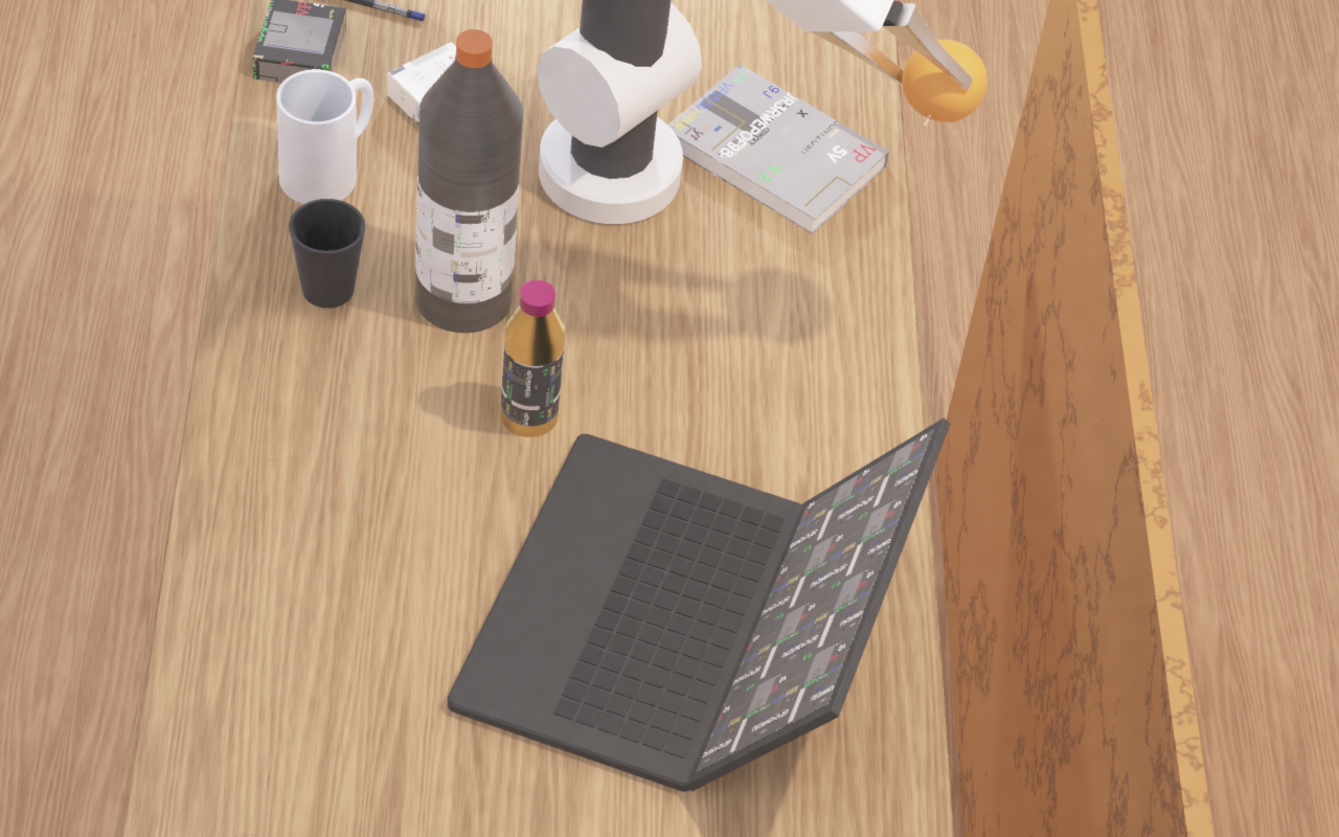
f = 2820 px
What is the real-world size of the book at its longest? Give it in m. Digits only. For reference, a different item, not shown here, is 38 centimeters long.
0.18
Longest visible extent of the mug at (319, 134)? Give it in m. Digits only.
0.12
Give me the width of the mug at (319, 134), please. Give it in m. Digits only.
0.07
